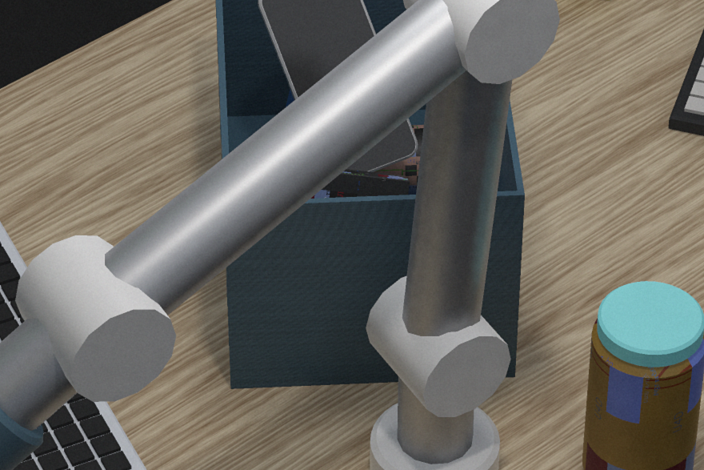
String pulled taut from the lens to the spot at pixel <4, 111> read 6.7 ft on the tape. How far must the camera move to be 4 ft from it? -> 2.7 ft
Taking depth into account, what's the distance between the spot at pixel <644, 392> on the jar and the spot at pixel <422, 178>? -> 0.6 ft
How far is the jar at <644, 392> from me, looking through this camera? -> 5.6 ft
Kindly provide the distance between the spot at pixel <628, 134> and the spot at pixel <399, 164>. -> 0.6 ft
